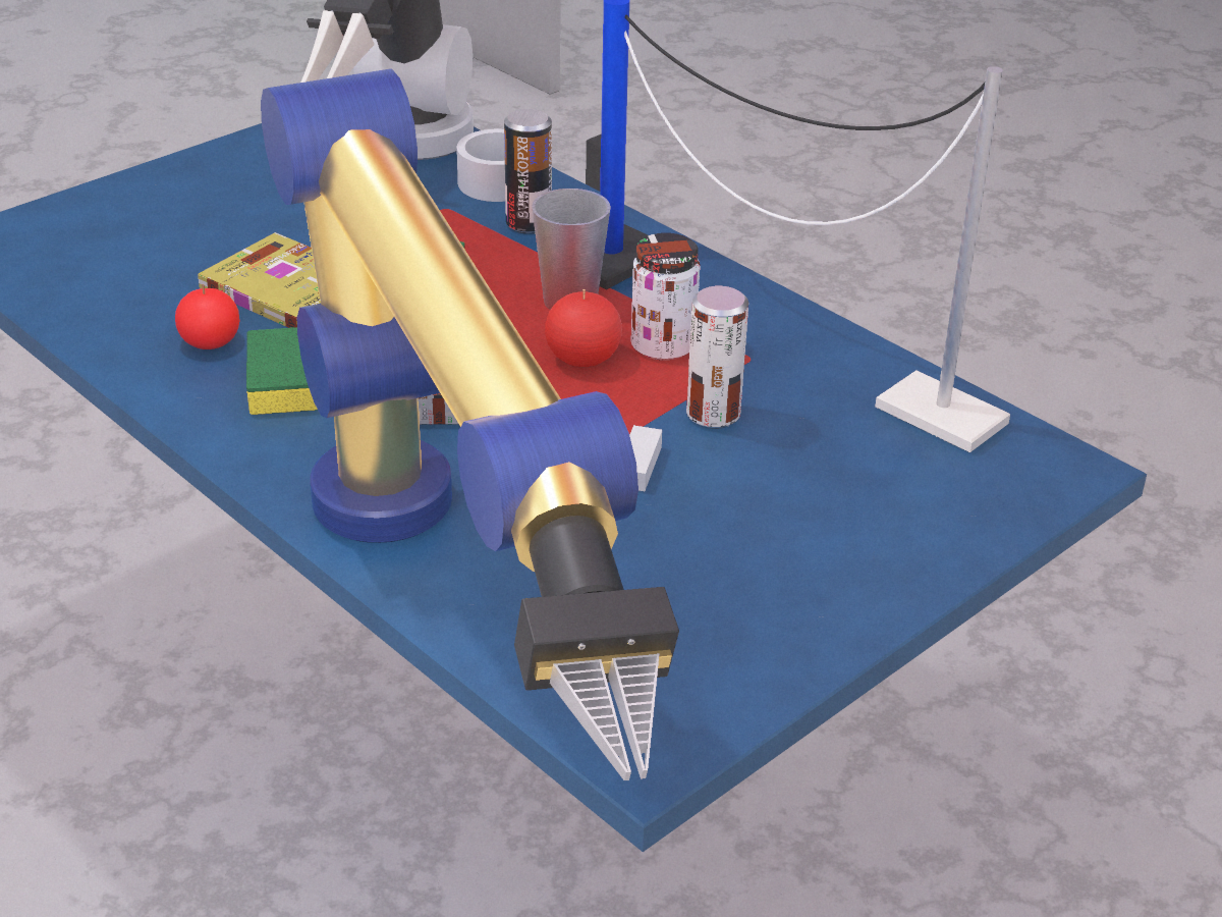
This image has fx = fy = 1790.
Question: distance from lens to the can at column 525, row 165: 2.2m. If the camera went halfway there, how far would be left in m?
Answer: 1.1m

